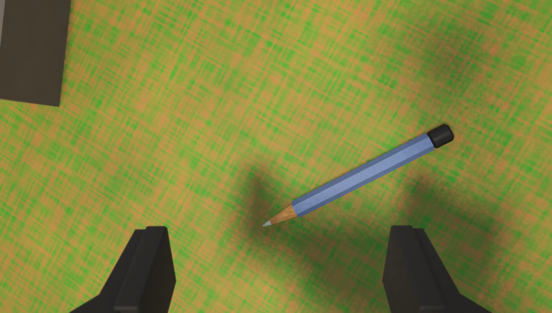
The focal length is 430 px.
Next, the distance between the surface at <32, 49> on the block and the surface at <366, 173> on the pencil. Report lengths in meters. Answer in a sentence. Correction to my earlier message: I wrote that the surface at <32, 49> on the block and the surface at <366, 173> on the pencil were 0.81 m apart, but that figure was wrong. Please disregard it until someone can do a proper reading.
As the crow flies, the surface at <32, 49> on the block to the surface at <366, 173> on the pencil is 0.17 m.
